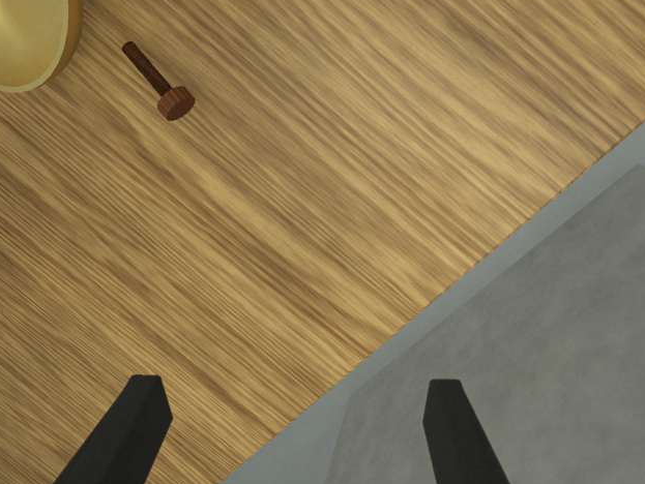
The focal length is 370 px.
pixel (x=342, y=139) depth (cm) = 19.2
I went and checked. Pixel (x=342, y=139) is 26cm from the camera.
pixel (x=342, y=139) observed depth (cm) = 26
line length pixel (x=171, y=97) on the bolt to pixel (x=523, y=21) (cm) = 22.8
